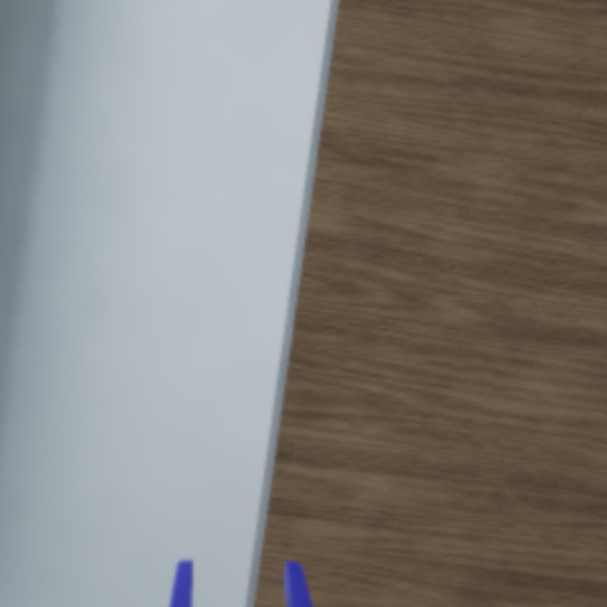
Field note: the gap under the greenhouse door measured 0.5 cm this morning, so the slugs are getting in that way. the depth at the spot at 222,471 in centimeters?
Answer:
18.1 cm
